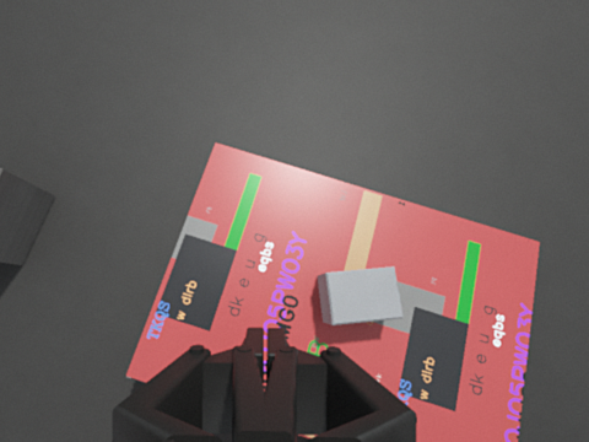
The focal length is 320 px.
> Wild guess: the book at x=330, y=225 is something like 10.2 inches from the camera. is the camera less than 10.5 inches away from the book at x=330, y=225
Yes
